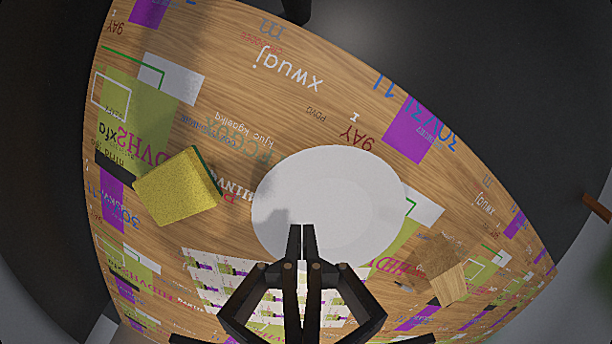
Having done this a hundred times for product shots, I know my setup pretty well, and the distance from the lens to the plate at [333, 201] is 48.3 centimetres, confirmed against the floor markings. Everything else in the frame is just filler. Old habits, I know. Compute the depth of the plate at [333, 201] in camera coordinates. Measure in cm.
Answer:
48.3 centimetres.
